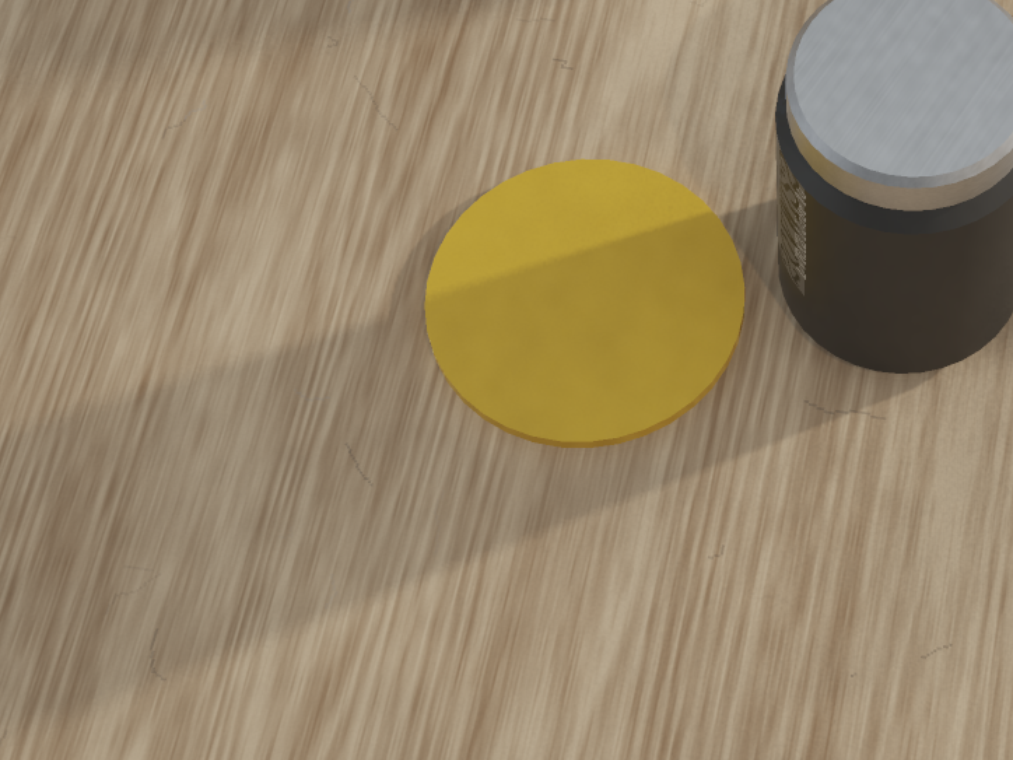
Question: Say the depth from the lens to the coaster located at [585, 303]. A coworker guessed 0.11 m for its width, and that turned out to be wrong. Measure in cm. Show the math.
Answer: Physical size ~ 8.8 cm
Edge pixels: (426, 303), (743, 303)
Size in pixels = 743 - 426 = 317 px
Focal length ~ 2760 px
Distance = focal length * physical size / size in pixels = 2760 * 8.8 / 317 = 76.6 cm
